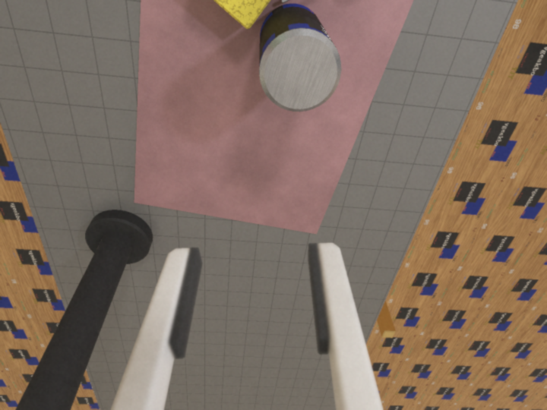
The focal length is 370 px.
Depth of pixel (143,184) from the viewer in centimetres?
50 cm
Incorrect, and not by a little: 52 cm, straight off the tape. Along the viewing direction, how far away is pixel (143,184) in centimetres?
52 cm
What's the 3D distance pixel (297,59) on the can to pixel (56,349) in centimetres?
36.7 cm
